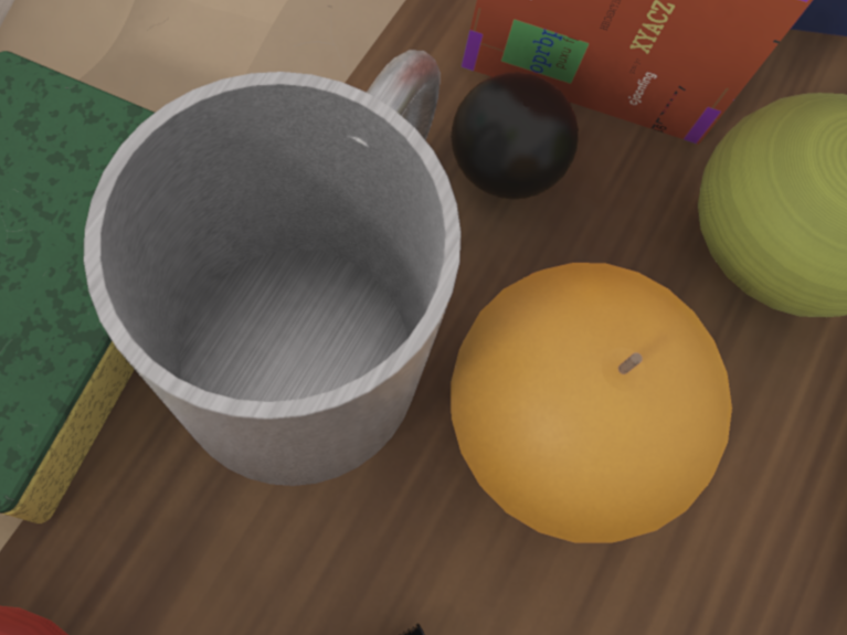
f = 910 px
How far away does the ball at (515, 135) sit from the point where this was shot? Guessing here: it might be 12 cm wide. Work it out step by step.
True size ≈ 3.8 cm
Endpoints: (457, 164), (571, 107)
Size in pixels = √((571 − 457)² + (164 − 107)²) = 127 px
Depth = focal length × true size ÷ size in pixels = 910 × 3.8 ÷ 127 = 27.2 cm
